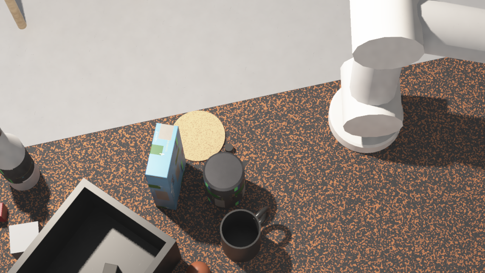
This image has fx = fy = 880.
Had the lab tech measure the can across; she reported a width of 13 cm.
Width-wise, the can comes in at 13 cm.
